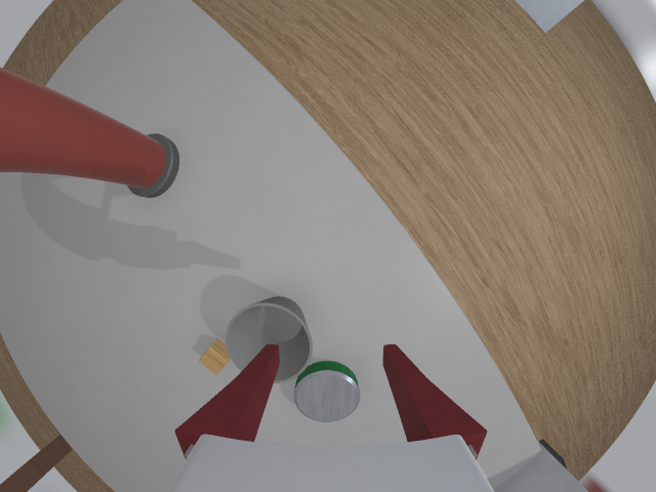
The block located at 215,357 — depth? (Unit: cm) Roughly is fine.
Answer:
30
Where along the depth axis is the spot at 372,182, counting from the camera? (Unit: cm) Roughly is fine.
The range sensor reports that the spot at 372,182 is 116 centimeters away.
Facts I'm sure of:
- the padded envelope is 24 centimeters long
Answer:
116
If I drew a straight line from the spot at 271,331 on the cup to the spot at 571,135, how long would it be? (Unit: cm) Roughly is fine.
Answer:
205
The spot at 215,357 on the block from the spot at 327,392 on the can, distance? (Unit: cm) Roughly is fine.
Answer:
15
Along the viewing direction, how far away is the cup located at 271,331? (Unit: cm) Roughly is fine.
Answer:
33
